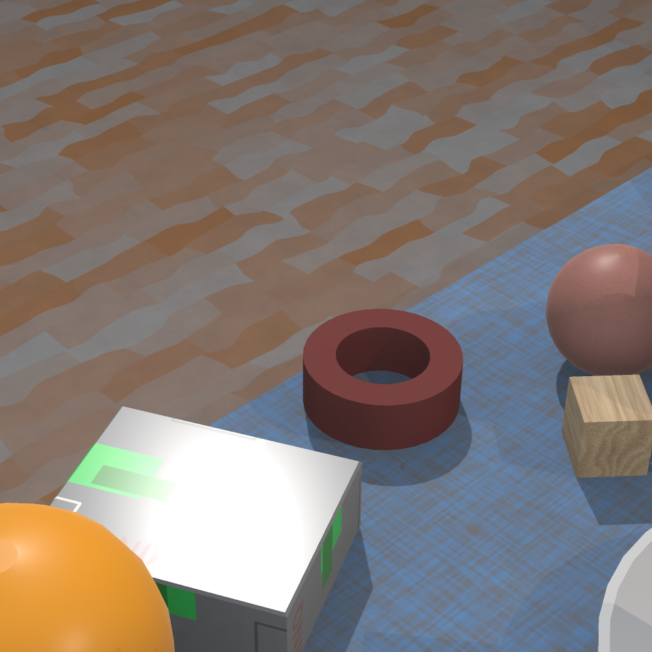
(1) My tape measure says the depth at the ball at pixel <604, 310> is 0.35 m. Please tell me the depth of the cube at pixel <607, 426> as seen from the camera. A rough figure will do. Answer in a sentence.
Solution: That's 0.33 m.
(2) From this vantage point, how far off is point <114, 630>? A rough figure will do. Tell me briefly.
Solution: 0.24 m from the camera.
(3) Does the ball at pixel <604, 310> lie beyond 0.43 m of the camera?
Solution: no
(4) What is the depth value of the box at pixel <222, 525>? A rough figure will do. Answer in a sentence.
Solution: That's 0.3 m.
